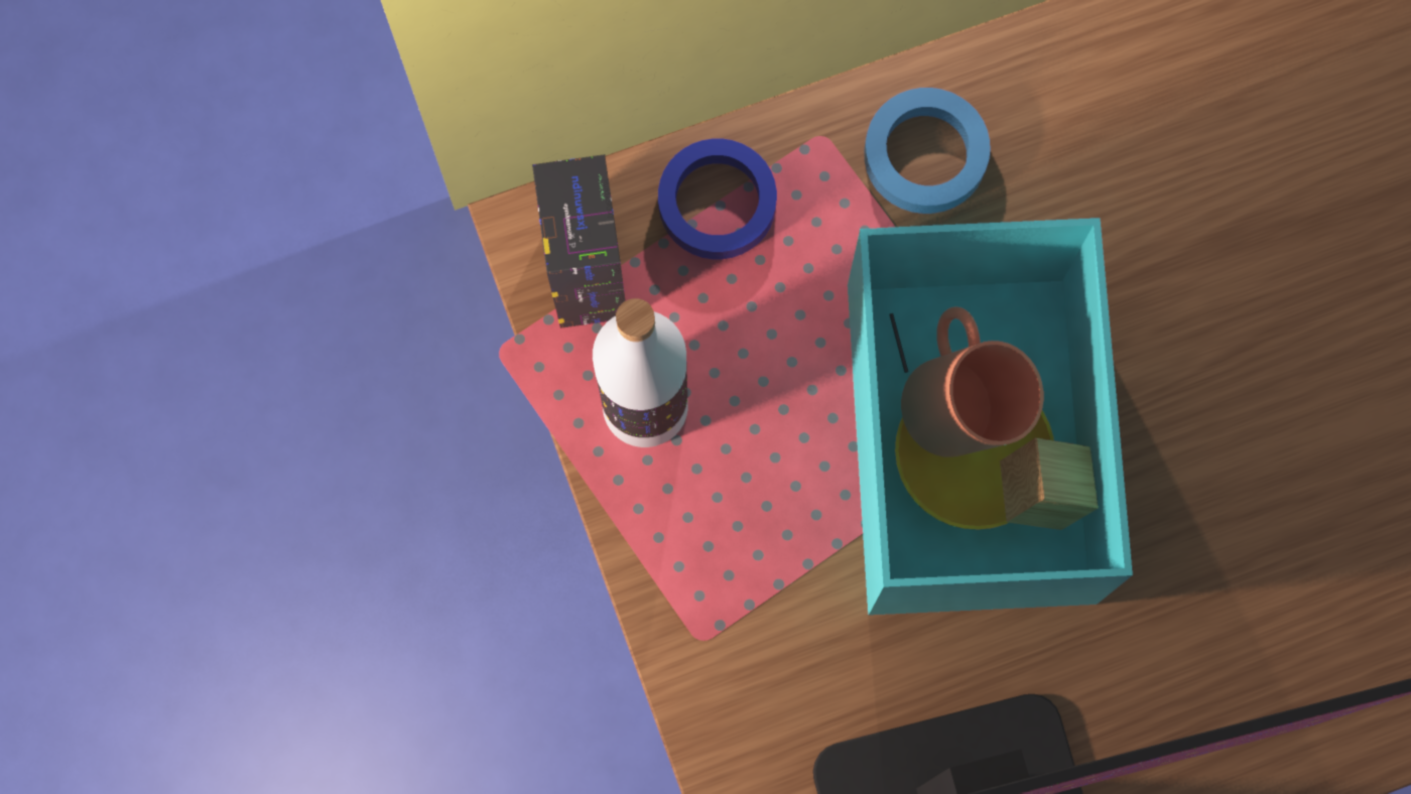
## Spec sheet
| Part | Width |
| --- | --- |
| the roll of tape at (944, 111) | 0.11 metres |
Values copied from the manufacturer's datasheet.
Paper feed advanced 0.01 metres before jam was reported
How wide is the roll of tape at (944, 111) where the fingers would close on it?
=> 0.11 metres wide.
